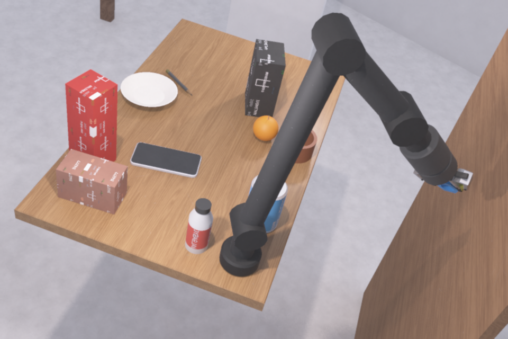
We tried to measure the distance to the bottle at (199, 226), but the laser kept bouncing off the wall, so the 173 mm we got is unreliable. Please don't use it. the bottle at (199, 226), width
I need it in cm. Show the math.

Distance from the camera: about 109.7 cm
Edges: (187, 223), (211, 228)
Size in pixels = sqrt((211 - 187)^2 + (228 - 223)^2) = 25 px
Focal length: about 580 px
Real size = distance from the camera * size in pixels / focal length = 109.7 * 25 / 580 = 4.7 cm
